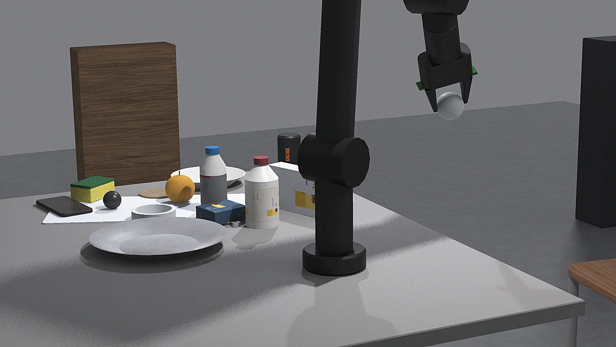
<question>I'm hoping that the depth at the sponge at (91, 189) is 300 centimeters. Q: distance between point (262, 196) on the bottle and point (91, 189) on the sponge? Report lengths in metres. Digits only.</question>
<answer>0.45</answer>
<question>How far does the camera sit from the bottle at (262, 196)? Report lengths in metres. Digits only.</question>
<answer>2.25</answer>
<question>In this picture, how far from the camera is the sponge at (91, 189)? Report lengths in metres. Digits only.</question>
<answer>2.48</answer>
